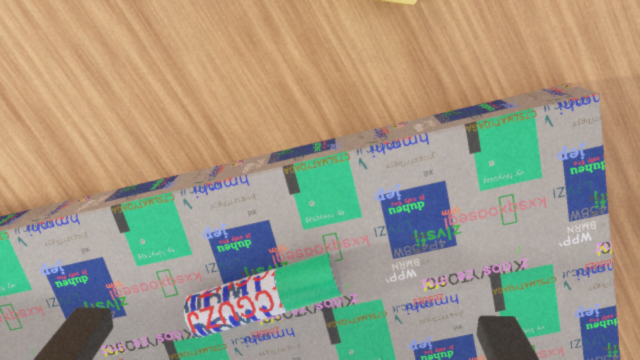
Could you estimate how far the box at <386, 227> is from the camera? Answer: 17.2 cm.
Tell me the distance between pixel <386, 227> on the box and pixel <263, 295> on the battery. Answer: 4.5 cm.
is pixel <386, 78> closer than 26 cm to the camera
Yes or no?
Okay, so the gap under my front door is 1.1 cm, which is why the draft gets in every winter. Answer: Yes.
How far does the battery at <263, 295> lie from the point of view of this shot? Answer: 16.5 cm.
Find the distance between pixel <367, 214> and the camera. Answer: 17 cm.
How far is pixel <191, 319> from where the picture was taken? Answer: 16.7 cm.
